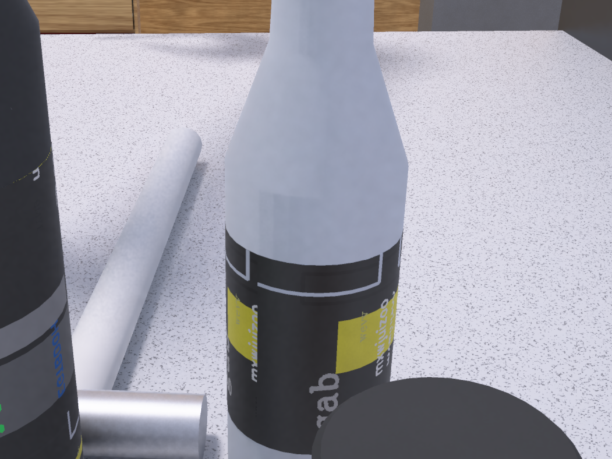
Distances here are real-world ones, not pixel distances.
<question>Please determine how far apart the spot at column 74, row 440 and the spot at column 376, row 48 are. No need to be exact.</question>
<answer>about 69 centimetres</answer>
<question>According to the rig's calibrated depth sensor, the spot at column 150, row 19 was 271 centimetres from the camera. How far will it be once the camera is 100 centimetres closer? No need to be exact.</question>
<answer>171 centimetres</answer>
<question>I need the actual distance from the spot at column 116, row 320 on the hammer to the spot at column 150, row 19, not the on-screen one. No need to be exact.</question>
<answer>about 241 centimetres</answer>
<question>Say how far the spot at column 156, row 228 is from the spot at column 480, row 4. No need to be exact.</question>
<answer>about 145 centimetres</answer>
